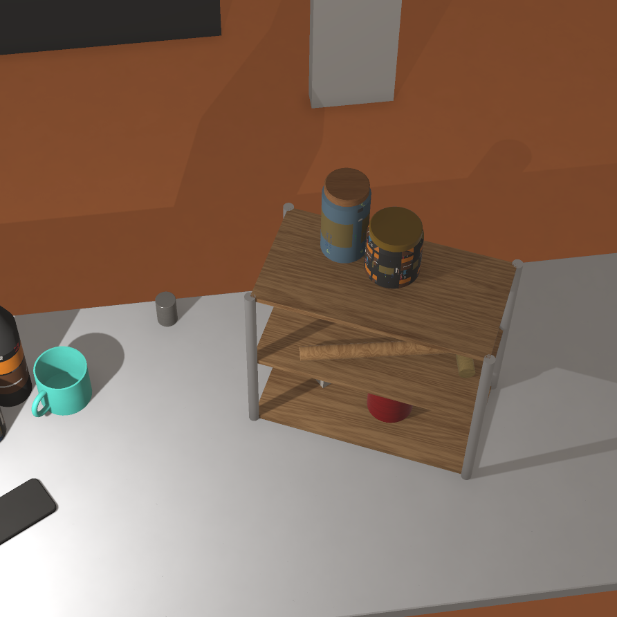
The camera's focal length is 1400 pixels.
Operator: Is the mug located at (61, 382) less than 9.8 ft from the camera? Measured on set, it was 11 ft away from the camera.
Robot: No
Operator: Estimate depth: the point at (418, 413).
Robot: Around 10.8 ft
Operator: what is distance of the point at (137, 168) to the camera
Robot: Around 17.7 ft
